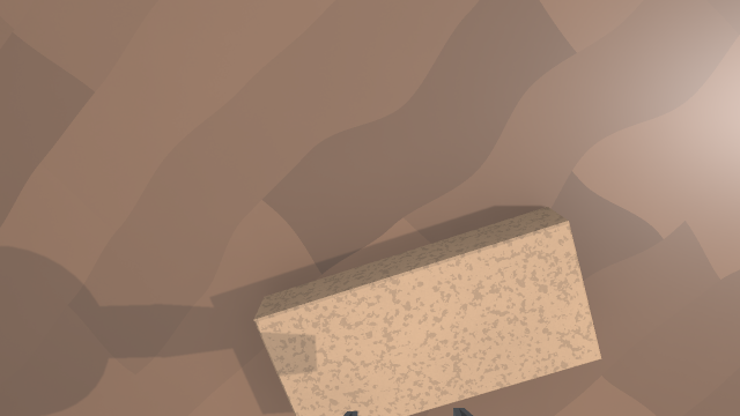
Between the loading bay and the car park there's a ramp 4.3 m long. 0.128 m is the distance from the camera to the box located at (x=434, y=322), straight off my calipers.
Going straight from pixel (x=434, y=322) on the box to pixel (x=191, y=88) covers 0.089 m.
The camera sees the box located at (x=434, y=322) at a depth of 0.128 m.
